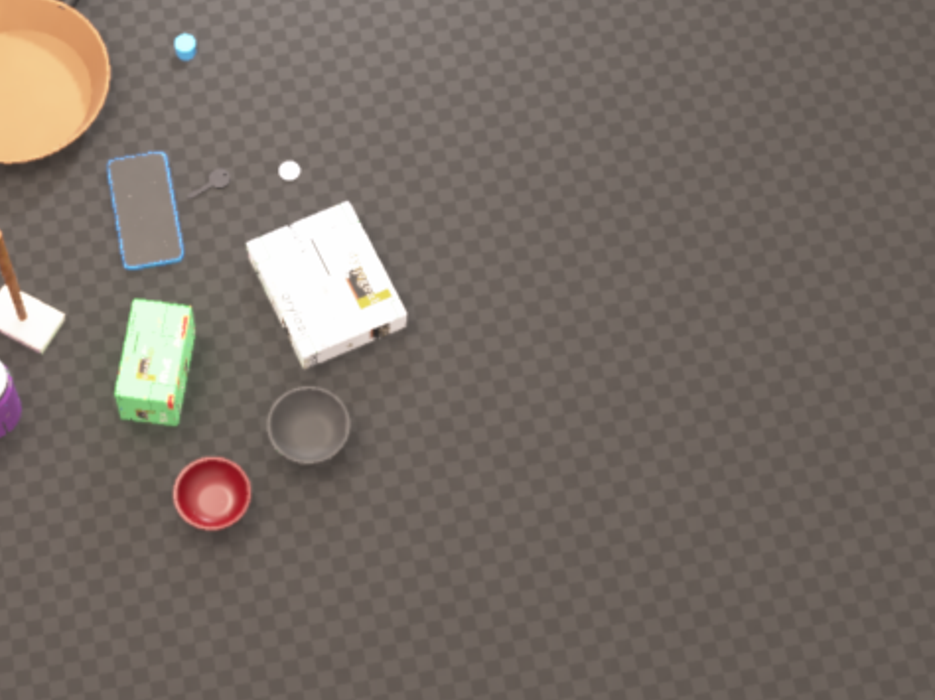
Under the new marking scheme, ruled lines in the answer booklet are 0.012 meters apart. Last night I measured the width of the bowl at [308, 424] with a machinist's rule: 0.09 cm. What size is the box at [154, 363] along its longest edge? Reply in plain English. Roughly 0.14 meters at its longest.
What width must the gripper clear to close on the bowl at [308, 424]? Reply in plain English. That 0.09 cm doesn't fit this picture. I'd estimate 0.09 meters.
